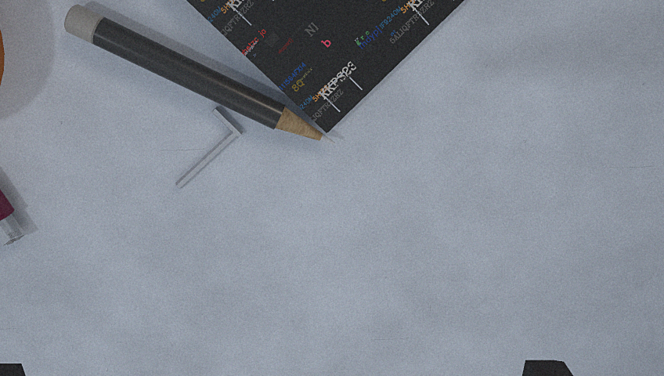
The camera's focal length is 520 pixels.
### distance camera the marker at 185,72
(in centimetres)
25.9 cm

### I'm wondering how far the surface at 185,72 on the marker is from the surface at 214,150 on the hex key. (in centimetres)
4.7 cm

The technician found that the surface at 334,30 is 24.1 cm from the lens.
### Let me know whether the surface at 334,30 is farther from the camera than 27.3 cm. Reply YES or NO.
NO

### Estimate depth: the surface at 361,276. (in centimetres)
30.9 cm

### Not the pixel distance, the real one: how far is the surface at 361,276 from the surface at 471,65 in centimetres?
13.6 cm

